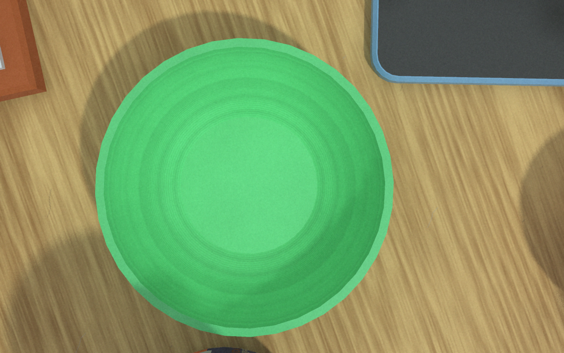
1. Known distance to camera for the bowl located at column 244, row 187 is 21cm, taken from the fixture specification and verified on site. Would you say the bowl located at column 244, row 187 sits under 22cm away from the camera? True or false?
True.
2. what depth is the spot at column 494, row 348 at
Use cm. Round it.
Roughly 21cm.
